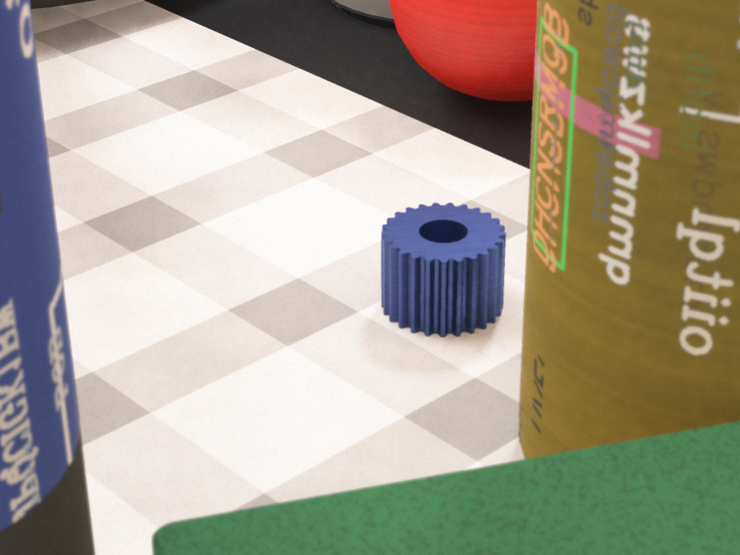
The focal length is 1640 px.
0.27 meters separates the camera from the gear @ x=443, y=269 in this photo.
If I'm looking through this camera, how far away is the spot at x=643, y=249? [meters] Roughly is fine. 0.2 meters.
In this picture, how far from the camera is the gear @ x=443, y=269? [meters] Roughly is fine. 0.27 meters.
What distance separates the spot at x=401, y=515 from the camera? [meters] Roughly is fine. 0.18 meters.
